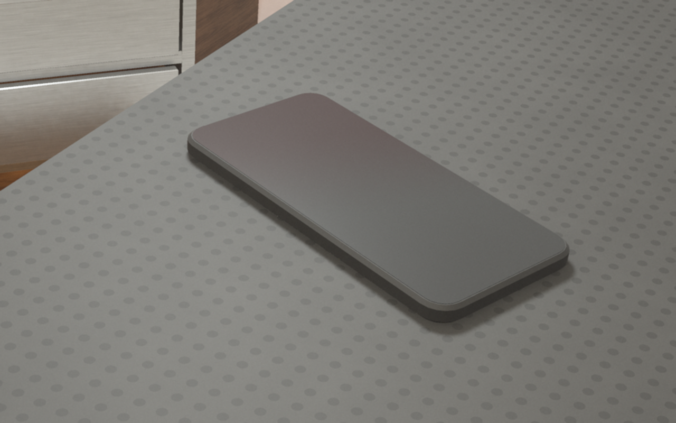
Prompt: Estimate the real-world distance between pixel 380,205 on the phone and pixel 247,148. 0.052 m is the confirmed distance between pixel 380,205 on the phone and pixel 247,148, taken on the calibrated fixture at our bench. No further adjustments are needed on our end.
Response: 0.052 m

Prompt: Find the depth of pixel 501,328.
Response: 0.396 m

